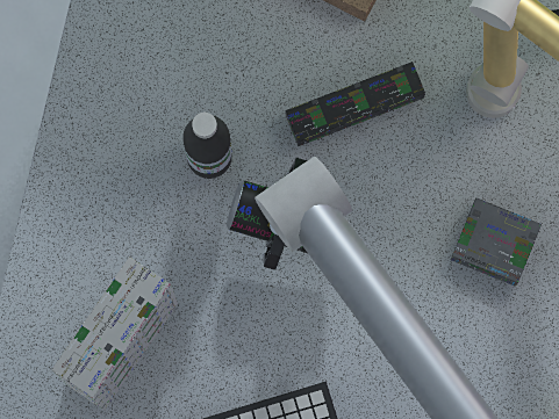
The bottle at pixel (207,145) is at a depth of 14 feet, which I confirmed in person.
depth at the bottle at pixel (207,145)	14 feet
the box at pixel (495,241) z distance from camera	15 feet
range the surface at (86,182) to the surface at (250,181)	1 foot
